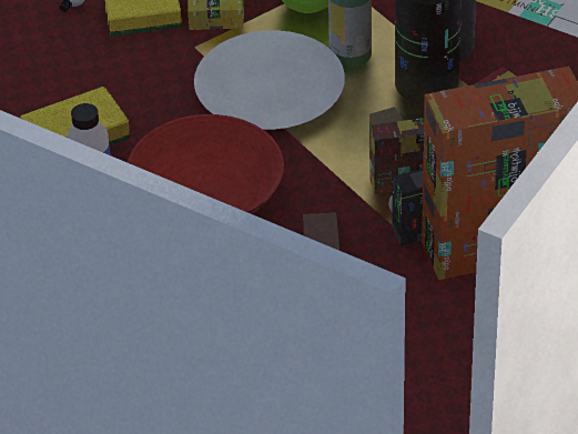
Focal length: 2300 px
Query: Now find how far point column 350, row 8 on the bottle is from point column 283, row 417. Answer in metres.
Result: about 0.82m
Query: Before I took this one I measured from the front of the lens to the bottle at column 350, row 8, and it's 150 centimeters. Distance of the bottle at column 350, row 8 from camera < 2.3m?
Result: yes
